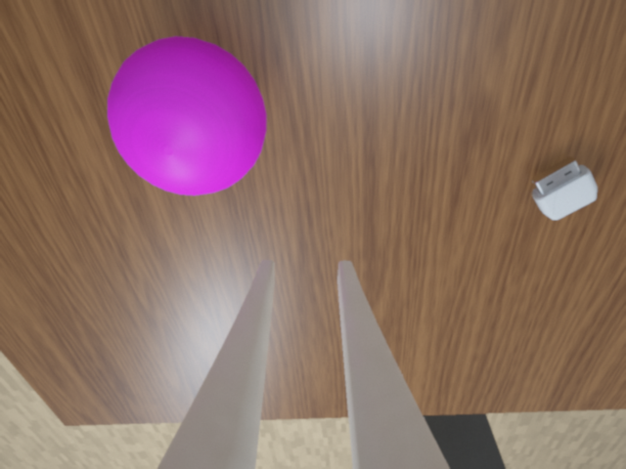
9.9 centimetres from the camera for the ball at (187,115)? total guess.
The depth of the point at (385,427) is 7.4 centimetres.
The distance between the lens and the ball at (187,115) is 12.1 centimetres.
